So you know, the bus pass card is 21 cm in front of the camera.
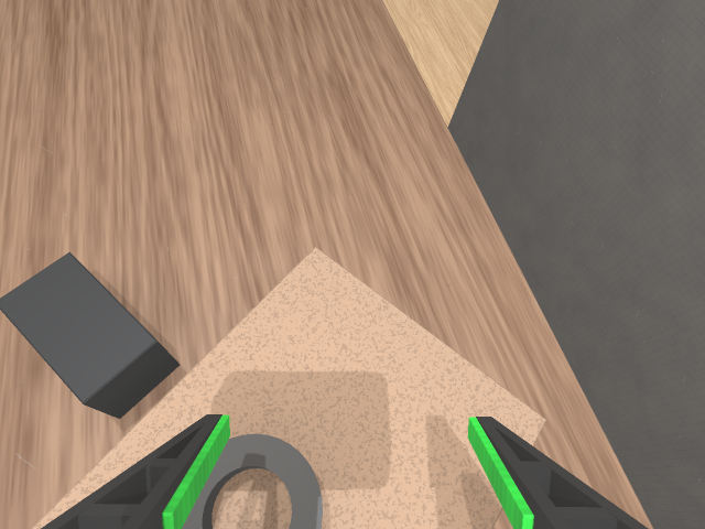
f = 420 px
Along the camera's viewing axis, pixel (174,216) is 32 cm out.
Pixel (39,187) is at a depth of 31 cm.
